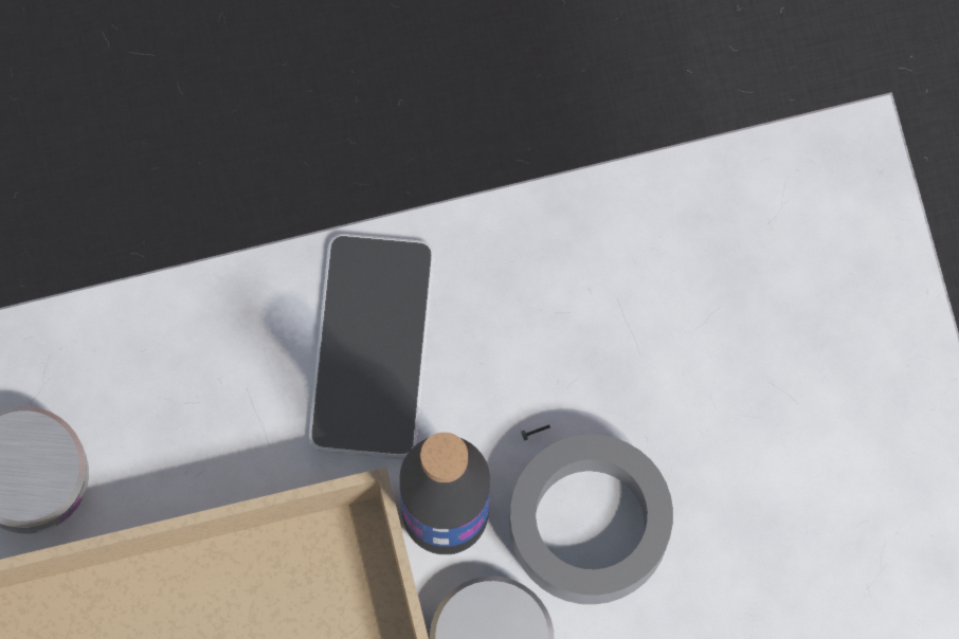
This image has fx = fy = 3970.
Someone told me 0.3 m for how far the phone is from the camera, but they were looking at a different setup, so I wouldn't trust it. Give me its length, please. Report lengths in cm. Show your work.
Depth ≈ 277.0 cm
Edge pixels: (361, 454), (382, 237)
Size in the image = √((382 - 361)² + (454 - 237)²) = 218 px
Physical size = depth × size in the image / focal length = 277.0 × 218 / 3970 = 15.2 cm
